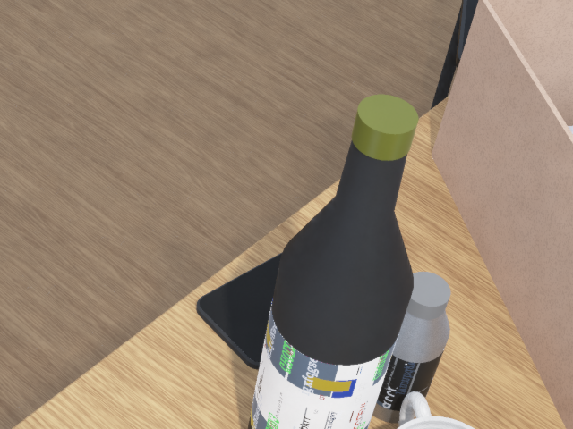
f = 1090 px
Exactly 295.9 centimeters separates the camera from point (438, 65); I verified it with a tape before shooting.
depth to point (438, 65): 295.9 centimeters
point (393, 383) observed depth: 80.8 centimeters
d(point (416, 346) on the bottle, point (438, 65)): 226.2 centimeters
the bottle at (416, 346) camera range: 77.7 centimeters
